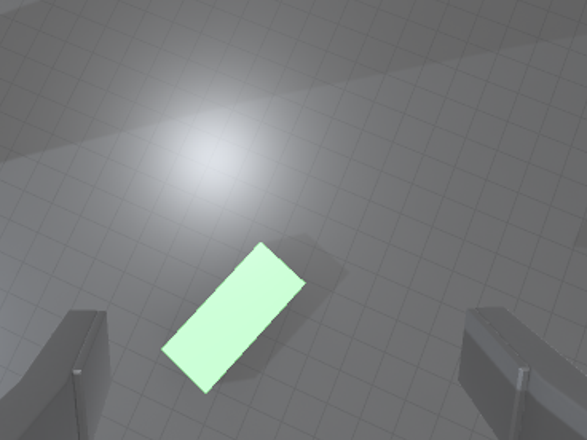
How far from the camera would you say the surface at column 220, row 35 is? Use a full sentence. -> The surface at column 220, row 35 sits 0.254m from the camera.
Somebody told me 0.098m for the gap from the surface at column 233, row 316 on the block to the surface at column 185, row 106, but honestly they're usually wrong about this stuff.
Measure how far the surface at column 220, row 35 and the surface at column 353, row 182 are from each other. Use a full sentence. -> The direct distance between the surface at column 220, row 35 and the surface at column 353, row 182 works out to 0.095m.
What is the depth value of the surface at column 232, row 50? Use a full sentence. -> The distance between the lens and the surface at column 232, row 50 is 0.254m.
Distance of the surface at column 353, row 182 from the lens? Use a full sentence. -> Measured from the camera, the surface at column 353, row 182 is 0.254m away.
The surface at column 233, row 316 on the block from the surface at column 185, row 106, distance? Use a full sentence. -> The straight-line distance between the surface at column 233, row 316 on the block and the surface at column 185, row 106 is 0.1m.
